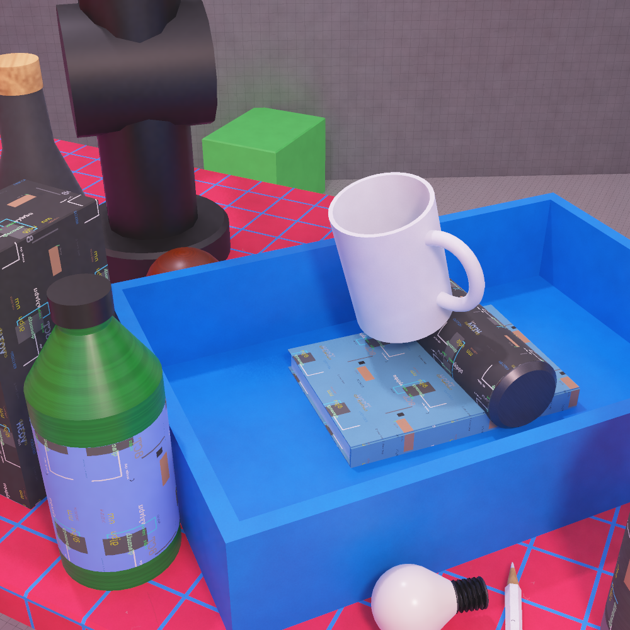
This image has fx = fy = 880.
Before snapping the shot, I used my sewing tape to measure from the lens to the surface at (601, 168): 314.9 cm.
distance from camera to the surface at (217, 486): 44.1 cm
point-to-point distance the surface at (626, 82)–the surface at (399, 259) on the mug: 273 cm
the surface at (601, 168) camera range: 314.9 cm
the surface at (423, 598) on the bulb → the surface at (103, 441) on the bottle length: 17.4 cm
